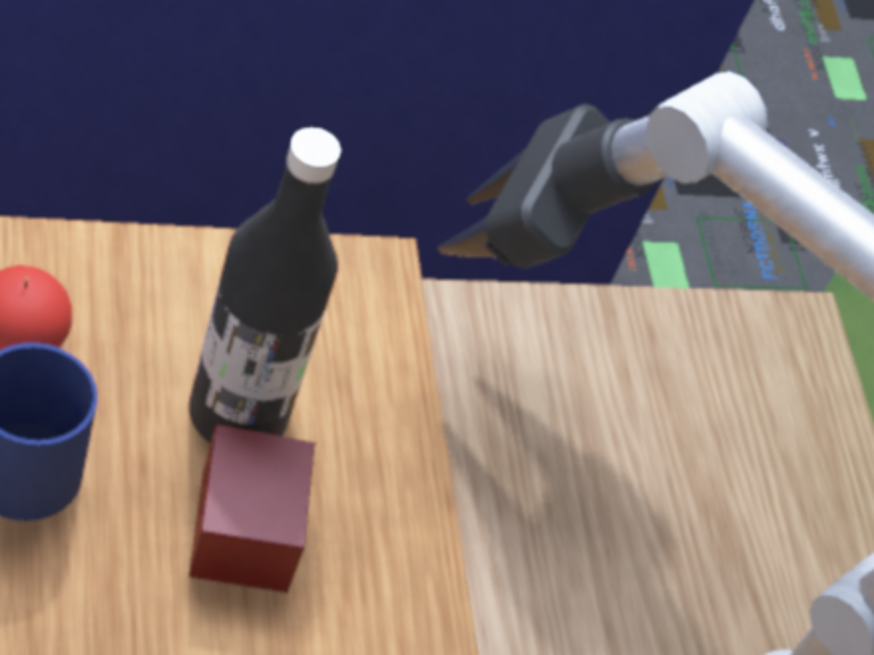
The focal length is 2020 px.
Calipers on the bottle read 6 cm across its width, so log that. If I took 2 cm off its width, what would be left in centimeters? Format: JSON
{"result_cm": 4}
